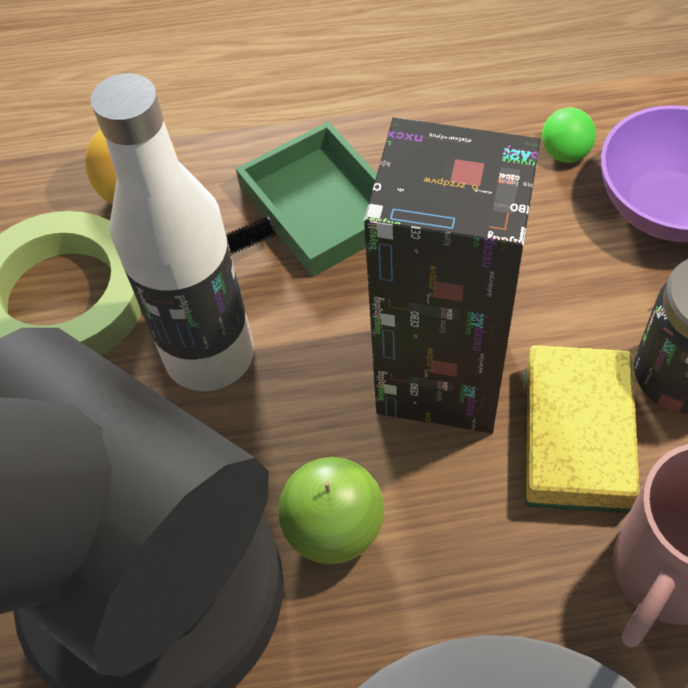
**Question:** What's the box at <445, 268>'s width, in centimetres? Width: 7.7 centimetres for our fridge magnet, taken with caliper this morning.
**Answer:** 7.5 centimetres.

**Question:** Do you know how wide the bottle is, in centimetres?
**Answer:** 5.8 centimetres.

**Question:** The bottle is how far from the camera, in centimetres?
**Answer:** 52 centimetres.

